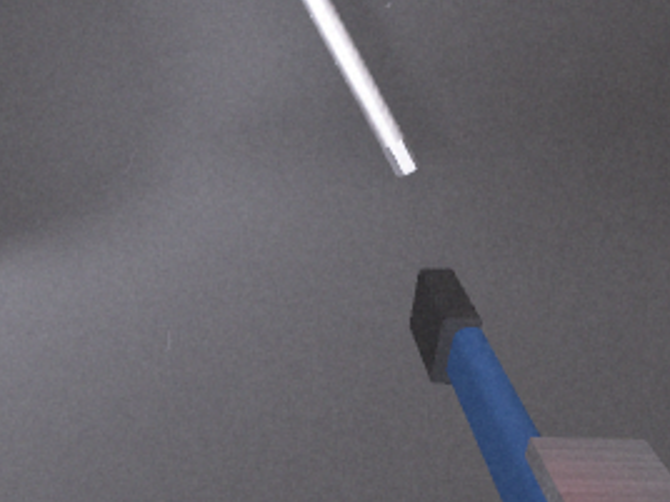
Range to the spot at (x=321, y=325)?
Roughly 0.202 m

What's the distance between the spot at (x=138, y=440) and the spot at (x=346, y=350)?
Roughly 0.078 m

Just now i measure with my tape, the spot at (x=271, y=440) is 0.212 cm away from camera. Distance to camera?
0.212 cm can't be right. It looks like about 0.212 m.

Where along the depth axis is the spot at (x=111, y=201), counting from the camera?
Roughly 0.182 m

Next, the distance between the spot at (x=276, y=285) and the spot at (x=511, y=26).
Roughly 0.108 m

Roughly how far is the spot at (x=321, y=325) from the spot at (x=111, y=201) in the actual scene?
Roughly 0.08 m

